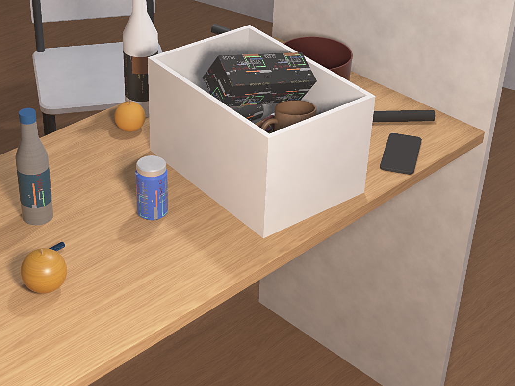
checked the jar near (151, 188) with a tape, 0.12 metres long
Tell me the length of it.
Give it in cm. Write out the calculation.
Real span = 12.0 cm, as given
Answer: 12.0 cm
